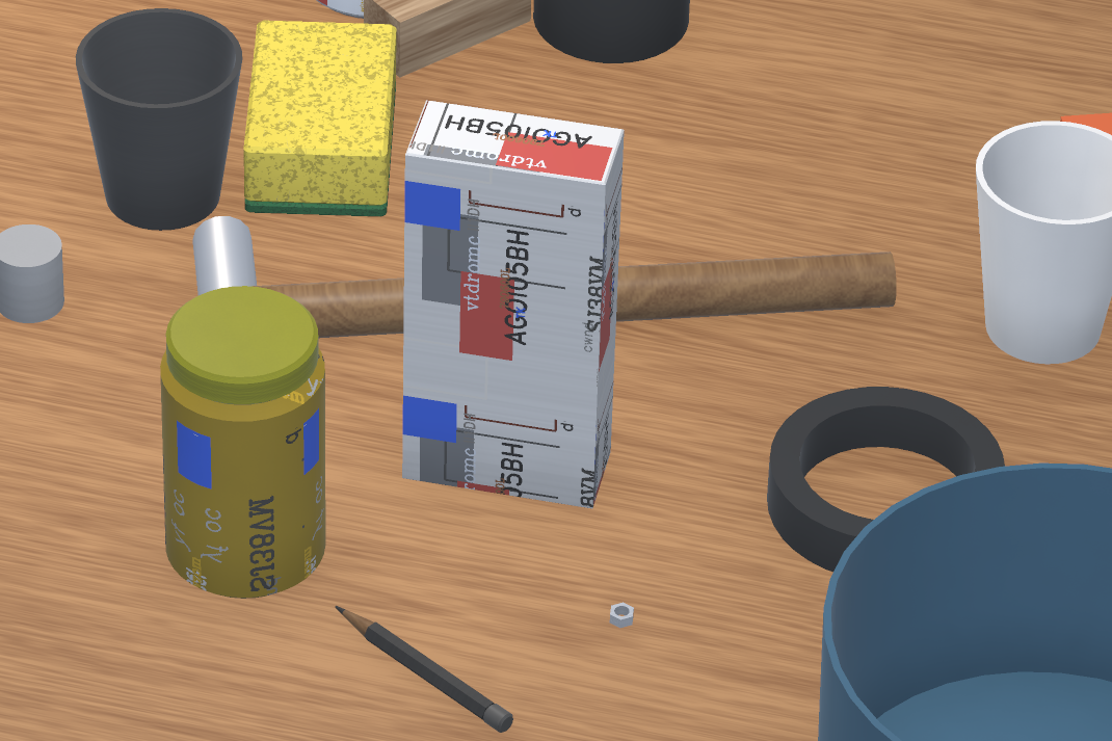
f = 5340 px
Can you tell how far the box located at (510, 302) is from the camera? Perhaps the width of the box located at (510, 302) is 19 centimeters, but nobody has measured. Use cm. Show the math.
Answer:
Real size ≈ 9.0 cm
Opposite edges: (404, 300), (615, 308)
Apparent size = √((615 − 404)² + (308 − 300)²) = 211 px
Distance from the camera = focal length × real size ÷ apparent size = 5340 × 9.0 ÷ 211 = 227.8 cm
